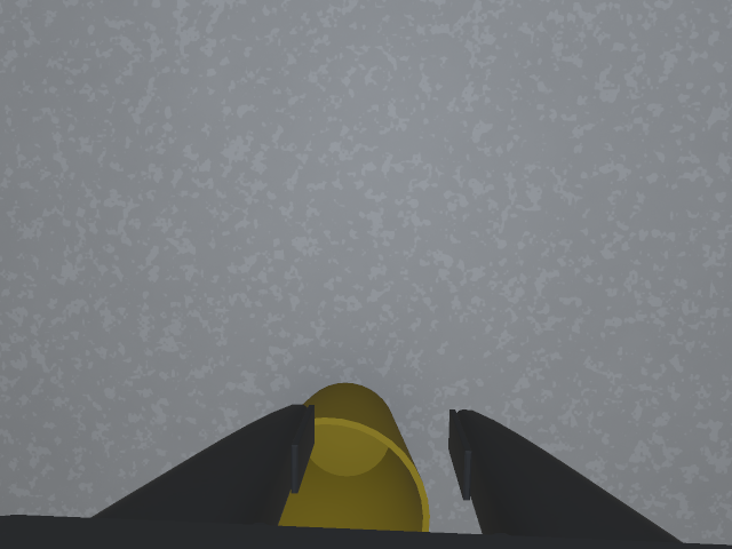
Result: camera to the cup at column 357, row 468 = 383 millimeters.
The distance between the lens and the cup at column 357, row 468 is 383 millimeters.
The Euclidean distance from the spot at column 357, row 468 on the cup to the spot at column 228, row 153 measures 283 millimeters.
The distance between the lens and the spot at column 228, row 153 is 375 millimeters.
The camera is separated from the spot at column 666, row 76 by 355 millimeters.
